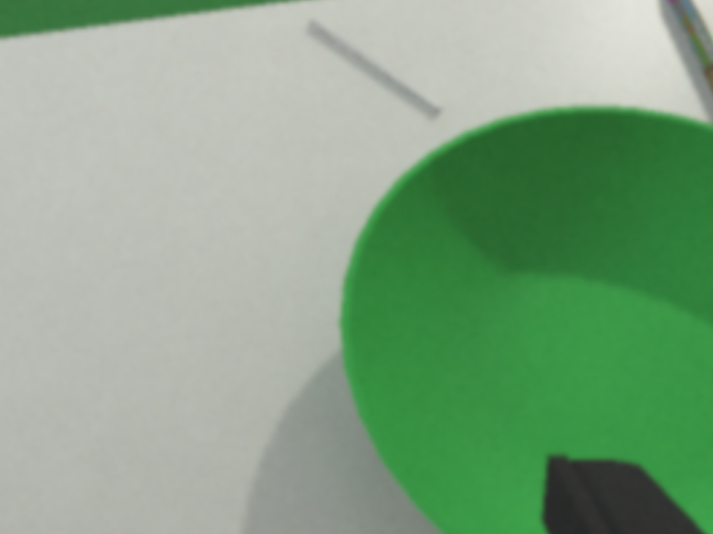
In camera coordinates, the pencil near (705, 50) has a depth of 416 mm.
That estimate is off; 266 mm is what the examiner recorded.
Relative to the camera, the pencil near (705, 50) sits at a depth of 266 mm.
